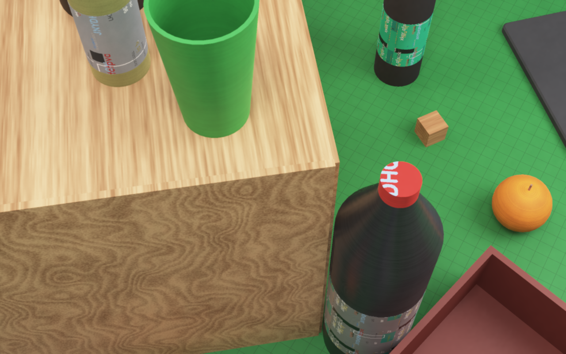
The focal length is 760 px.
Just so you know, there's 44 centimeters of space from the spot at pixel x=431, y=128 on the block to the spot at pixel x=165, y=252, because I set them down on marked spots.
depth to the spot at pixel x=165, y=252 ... 59.3 centimeters
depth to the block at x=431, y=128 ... 91.9 centimeters
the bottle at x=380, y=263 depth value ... 58.4 centimeters
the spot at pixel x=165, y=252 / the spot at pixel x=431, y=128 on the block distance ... 44 centimeters
